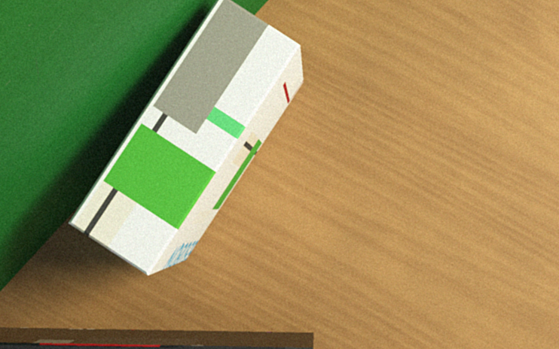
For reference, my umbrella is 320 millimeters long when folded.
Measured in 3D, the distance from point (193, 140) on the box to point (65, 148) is 40 millimeters.
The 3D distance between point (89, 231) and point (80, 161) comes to 40 millimeters.
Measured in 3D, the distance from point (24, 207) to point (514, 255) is 184 millimeters.
